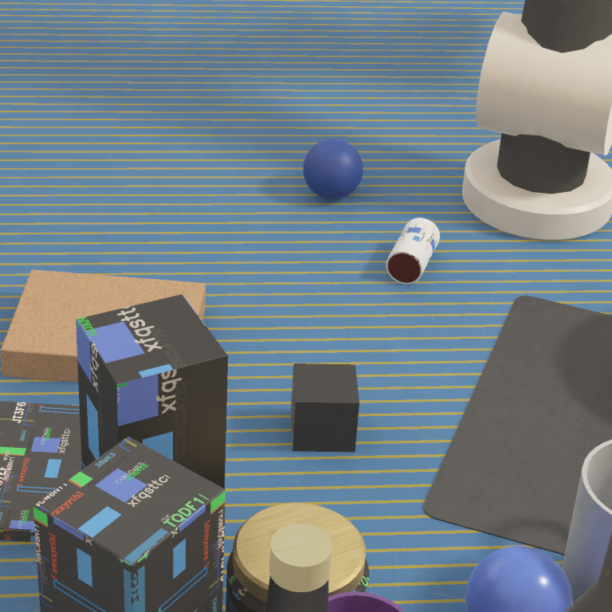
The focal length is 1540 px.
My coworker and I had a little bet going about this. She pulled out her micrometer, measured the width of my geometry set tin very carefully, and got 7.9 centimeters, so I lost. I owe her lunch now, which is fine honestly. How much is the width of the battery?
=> 3.2 centimeters.
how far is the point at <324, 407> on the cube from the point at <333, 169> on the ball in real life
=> 35.2 centimeters.
